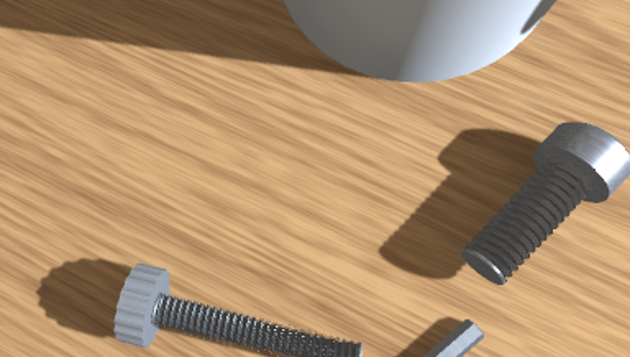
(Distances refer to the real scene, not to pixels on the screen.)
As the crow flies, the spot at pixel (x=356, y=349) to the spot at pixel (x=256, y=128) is 6.2 cm.
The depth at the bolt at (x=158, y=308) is 12.9 cm.
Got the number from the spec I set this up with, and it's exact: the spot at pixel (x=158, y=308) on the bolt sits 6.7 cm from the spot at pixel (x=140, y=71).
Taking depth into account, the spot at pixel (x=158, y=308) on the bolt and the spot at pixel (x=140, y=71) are 6.7 cm apart.
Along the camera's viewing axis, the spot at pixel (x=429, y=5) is 12 cm out.
